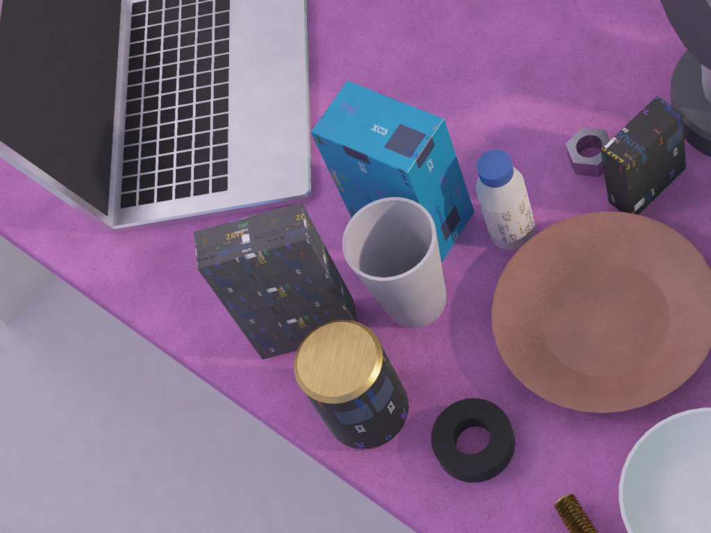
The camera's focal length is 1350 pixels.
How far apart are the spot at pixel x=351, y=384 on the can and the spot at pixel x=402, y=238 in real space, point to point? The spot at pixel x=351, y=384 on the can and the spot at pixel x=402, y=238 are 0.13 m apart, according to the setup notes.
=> 0.13 m
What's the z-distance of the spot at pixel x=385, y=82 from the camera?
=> 1.029 m
